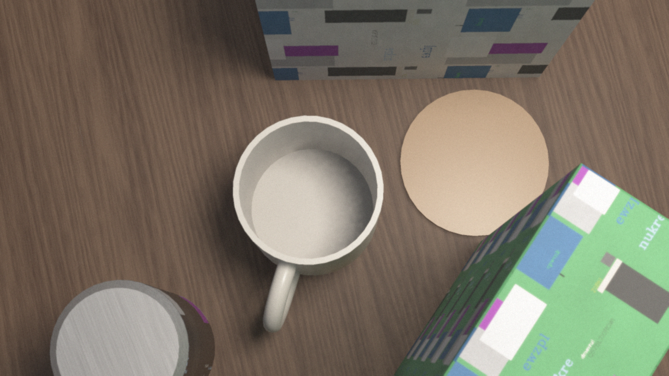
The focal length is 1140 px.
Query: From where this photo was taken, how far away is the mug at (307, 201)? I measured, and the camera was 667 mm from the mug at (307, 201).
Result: That's 667 mm.
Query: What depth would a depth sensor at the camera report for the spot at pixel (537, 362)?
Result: 375 mm from the camera.
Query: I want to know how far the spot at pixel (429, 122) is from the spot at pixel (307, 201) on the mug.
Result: It comes to 86 mm.
